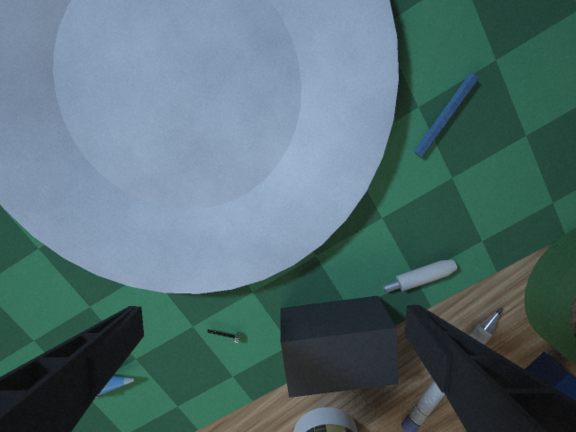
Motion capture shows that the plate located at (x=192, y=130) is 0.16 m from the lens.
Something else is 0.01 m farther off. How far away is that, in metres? 0.17
